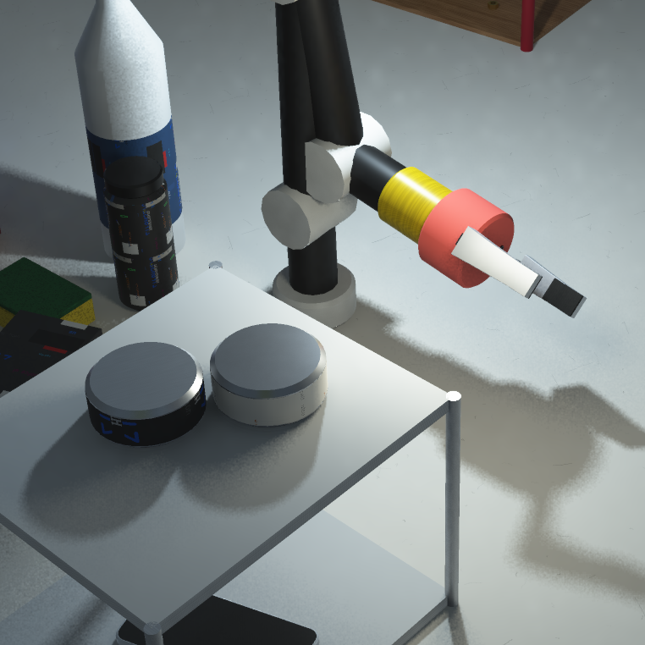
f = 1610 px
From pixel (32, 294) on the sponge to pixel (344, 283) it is 312 millimetres.
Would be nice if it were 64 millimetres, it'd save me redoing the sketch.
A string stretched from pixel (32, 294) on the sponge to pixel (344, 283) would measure 312 millimetres.
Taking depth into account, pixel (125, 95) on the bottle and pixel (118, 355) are 473 millimetres apart.
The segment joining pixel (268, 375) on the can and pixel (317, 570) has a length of 249 millimetres.
